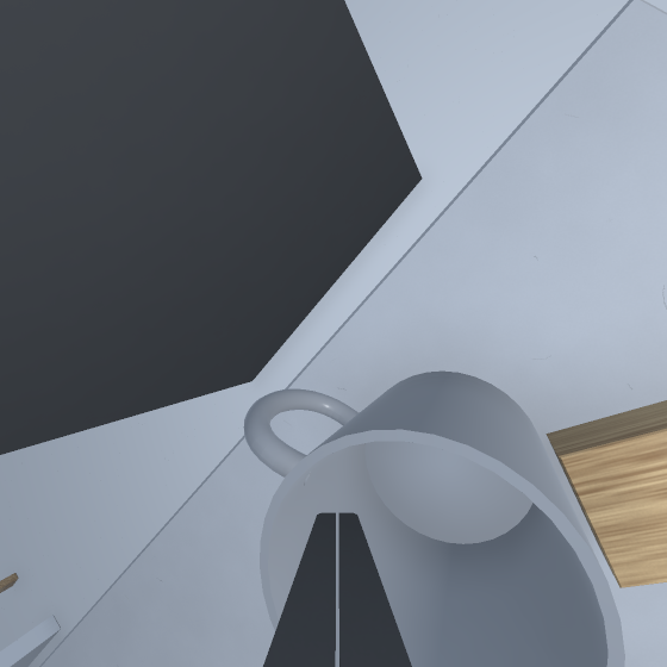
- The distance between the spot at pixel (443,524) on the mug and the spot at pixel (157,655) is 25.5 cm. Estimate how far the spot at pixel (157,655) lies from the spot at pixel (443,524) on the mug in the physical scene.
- 25.5 cm
